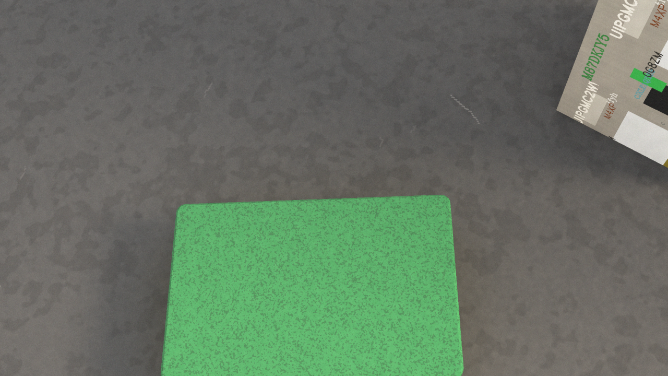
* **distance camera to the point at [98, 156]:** 340 millimetres
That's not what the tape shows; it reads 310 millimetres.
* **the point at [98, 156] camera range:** 310 millimetres
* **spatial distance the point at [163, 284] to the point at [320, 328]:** 75 millimetres
